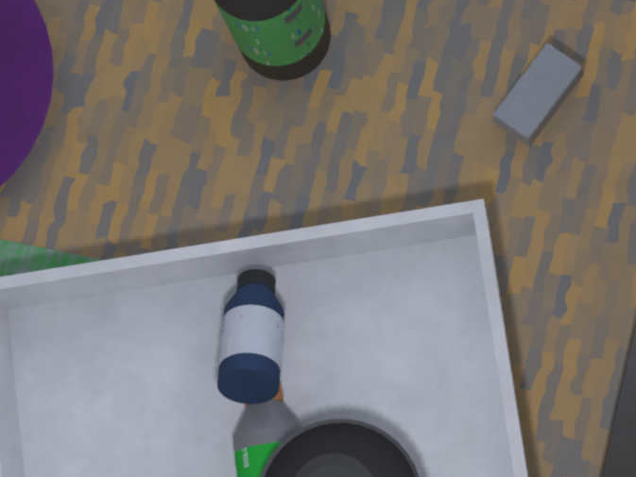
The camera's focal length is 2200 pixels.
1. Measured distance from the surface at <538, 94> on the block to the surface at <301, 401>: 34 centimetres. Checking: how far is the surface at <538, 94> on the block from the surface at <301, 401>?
34 centimetres
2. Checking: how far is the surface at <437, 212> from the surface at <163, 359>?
28 centimetres
